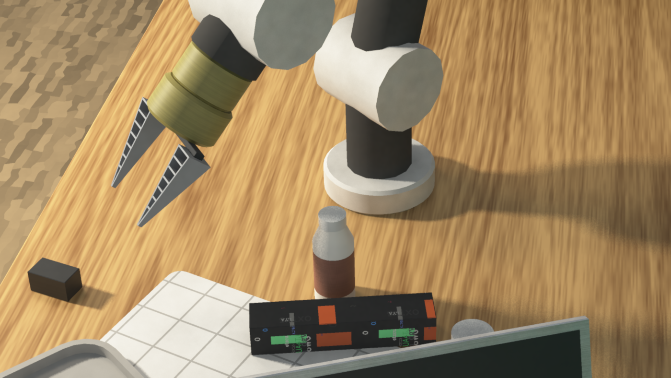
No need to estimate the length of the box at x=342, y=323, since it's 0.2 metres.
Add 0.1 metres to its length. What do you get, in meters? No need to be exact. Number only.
0.3
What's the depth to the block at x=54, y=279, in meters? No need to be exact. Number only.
1.6
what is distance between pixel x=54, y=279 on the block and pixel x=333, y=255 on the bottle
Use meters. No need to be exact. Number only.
0.3
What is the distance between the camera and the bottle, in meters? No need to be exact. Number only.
1.6
